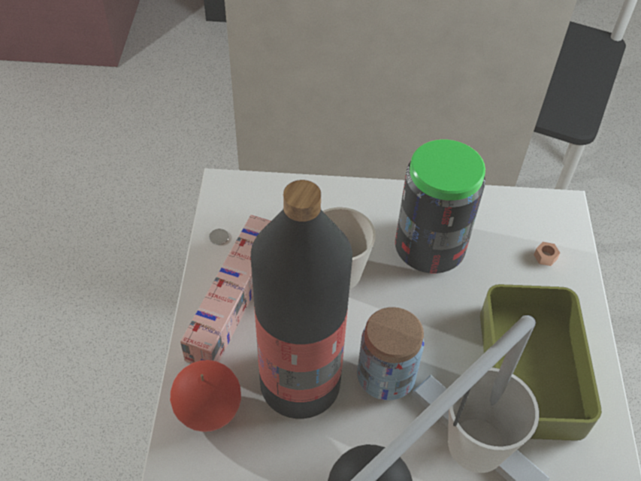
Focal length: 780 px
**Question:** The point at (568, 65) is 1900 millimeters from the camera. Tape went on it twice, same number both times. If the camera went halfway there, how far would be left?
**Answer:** 950 millimeters

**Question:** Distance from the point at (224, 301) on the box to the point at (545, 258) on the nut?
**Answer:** 394 millimeters

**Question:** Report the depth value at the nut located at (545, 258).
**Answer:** 953 millimeters

